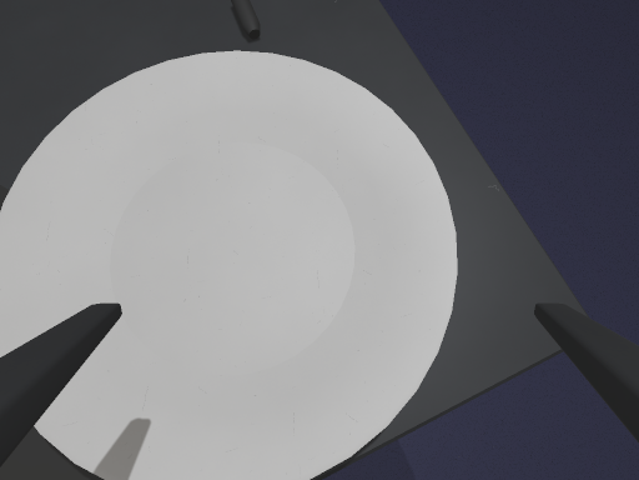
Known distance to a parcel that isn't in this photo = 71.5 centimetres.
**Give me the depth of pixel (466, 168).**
The depth is 24.9 centimetres.

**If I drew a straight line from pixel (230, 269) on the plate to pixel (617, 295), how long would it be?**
Roughly 125.7 centimetres in a straight line.

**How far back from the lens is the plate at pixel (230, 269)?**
About 22.2 centimetres from the camera.

